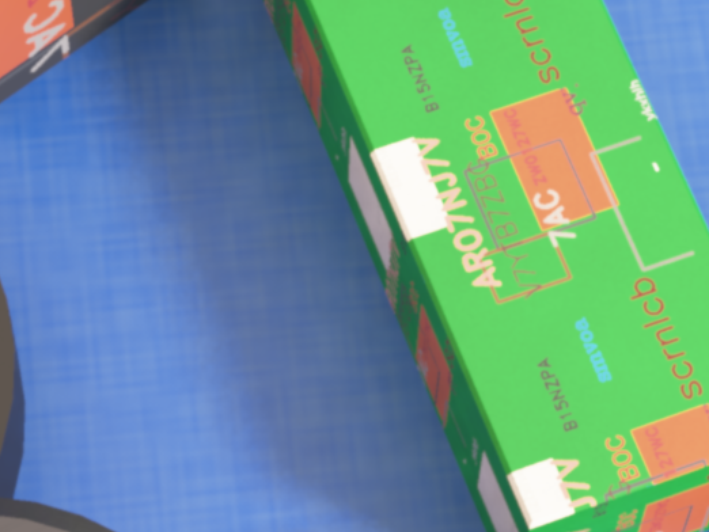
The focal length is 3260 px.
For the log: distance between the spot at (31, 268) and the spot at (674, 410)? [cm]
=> 11.8
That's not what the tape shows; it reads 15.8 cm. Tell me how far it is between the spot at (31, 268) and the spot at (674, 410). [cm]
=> 15.8
